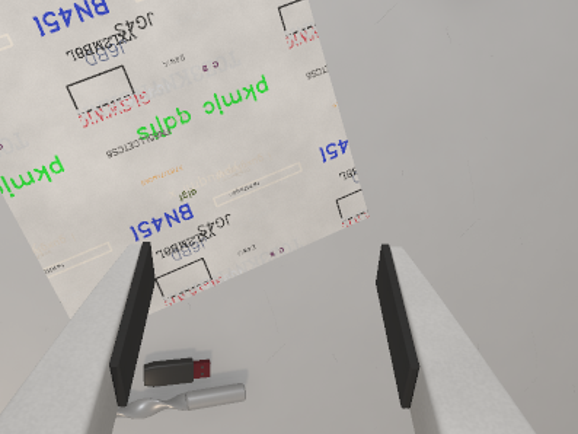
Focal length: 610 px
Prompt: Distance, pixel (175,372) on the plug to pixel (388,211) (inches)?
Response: Around 7.3 inches.

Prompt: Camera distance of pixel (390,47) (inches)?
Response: Around 15.6 inches.

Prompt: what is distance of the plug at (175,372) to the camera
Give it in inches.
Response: Around 16.3 inches.

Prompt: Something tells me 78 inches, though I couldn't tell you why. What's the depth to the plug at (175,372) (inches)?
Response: Around 16.3 inches.

